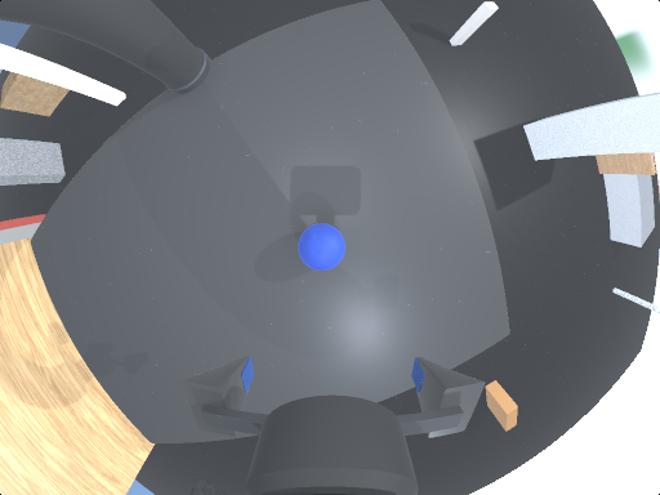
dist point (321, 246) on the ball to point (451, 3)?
1993 mm
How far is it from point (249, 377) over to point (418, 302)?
347 mm
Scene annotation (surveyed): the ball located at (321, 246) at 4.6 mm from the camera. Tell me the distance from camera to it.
I think there's been a mix-up: it looks like 326 mm, not 4.6 mm.
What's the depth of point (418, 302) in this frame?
416 mm
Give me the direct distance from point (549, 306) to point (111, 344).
2518 mm
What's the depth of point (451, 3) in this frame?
1030 mm
